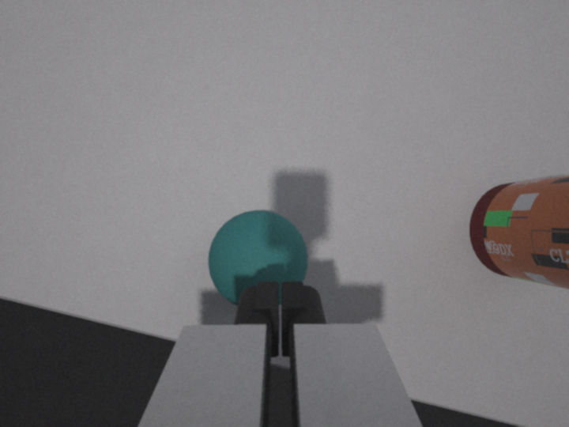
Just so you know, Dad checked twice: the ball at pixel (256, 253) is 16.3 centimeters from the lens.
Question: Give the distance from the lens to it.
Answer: Based on your figure, 16.3 centimeters.

